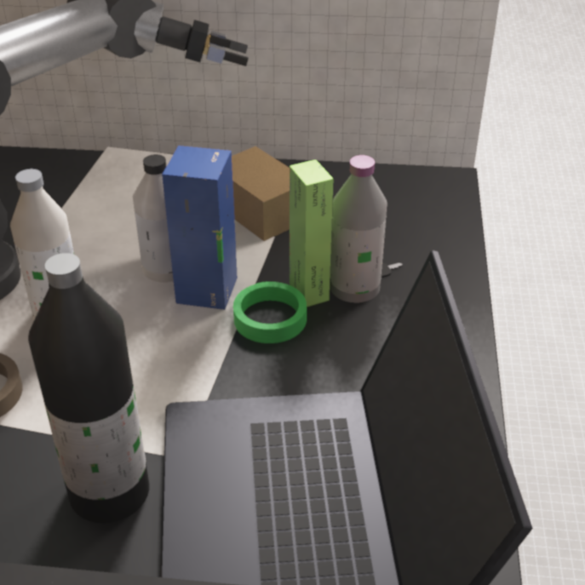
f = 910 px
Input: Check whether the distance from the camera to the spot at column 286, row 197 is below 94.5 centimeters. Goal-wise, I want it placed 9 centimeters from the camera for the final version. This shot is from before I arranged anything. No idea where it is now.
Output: no
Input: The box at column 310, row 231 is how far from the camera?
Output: 114 centimeters
